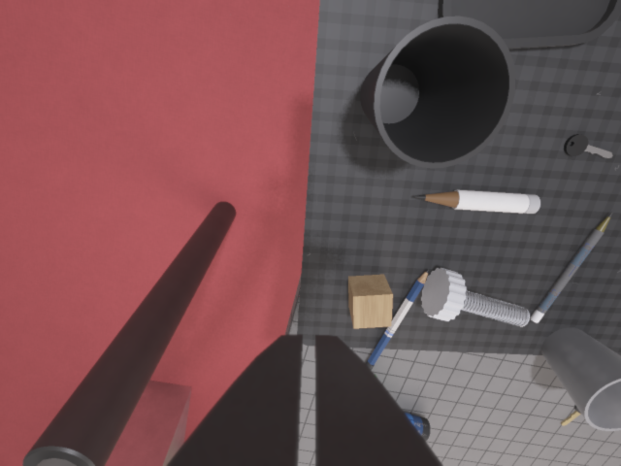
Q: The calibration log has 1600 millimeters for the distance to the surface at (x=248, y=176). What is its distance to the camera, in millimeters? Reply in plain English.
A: 1600 millimeters, as you mentioned.
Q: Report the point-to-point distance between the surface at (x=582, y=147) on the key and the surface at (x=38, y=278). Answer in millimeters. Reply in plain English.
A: It comes to 2270 millimeters.
